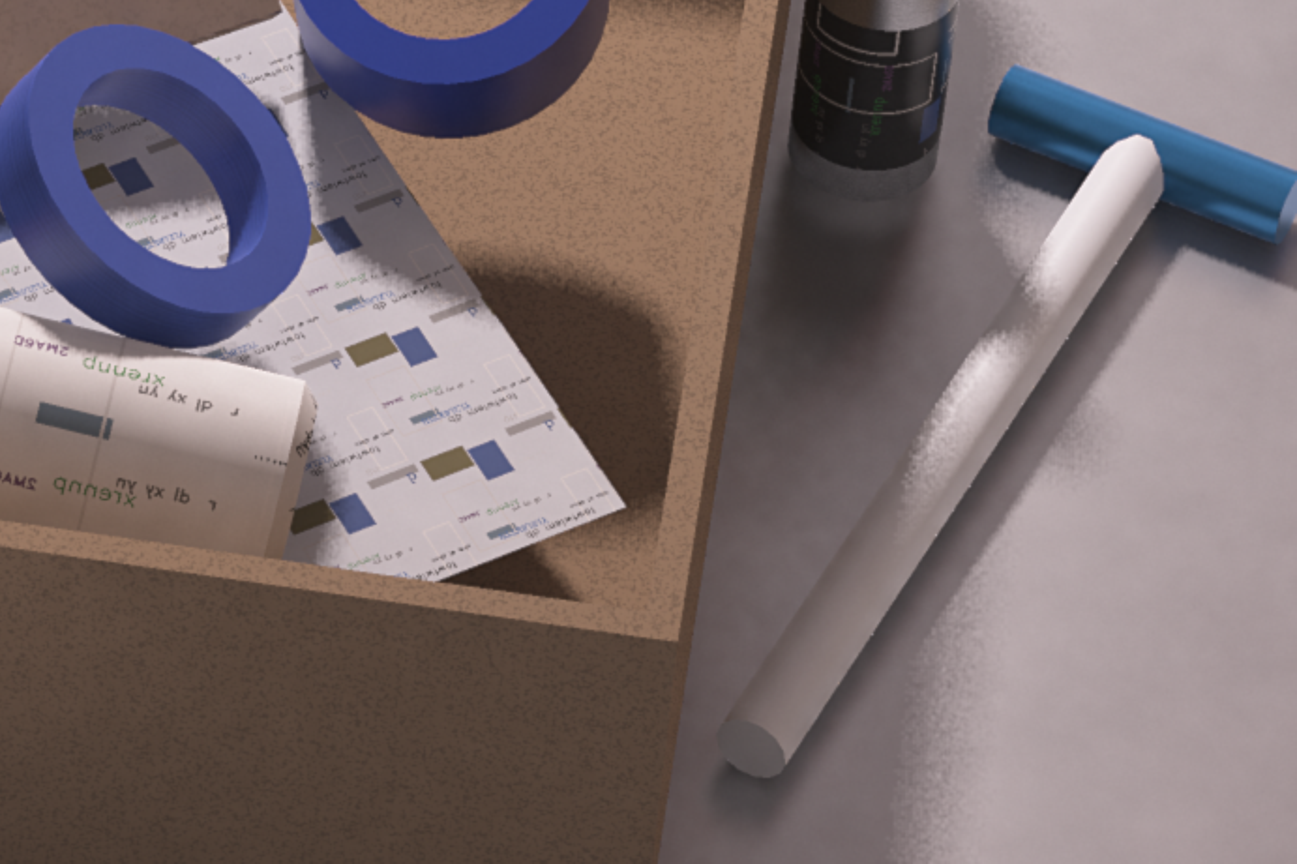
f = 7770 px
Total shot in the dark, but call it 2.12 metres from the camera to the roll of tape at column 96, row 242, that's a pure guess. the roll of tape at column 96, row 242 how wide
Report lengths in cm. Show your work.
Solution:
Depth ≈ 253.0 cm
Opposite edges: (35, 66), (264, 308)
Span in the image = sqrt((264 - 35)^2 + (308 - 66)^2) = 333 px
Physical span = depth * span in the image / focal length = 253.0 * 333 / 7770 = 10.8 cm
